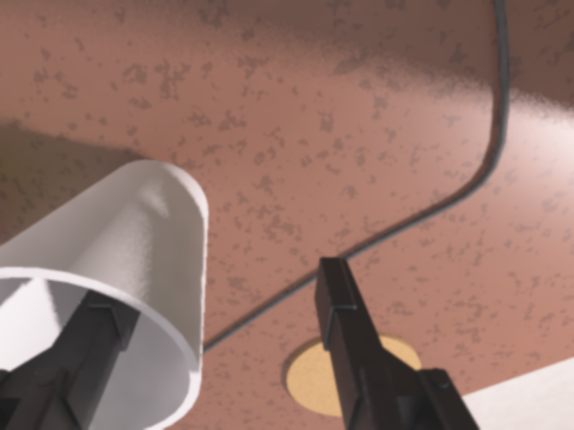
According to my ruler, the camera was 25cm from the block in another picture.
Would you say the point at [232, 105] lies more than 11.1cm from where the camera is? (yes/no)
Yes
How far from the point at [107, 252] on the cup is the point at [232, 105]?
That's roughly 9.4cm.
